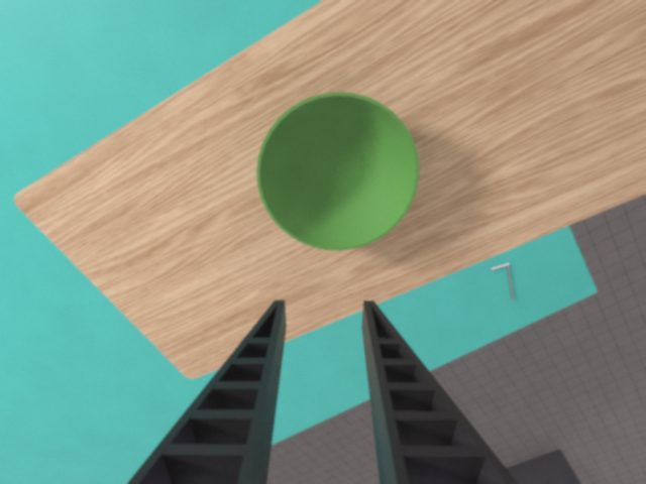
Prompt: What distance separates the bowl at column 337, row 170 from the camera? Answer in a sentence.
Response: The distance from the camera to the bowl at column 337, row 170 is 38.1 centimeters.

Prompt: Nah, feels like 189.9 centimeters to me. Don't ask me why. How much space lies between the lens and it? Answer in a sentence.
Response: The bowl at column 337, row 170 is at a depth of 38.1 centimeters.

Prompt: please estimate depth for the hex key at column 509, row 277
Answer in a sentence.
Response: The distance from the camera to the hex key at column 509, row 277 is 44.6 centimeters.

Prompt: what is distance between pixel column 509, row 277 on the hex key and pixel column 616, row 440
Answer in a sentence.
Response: The distance from pixel column 509, row 277 on the hex key to pixel column 616, row 440 is 188.4 centimeters.

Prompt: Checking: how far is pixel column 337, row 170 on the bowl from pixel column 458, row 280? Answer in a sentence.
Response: The straight-line distance between pixel column 337, row 170 on the bowl and pixel column 458, row 280 is 21.4 centimeters.

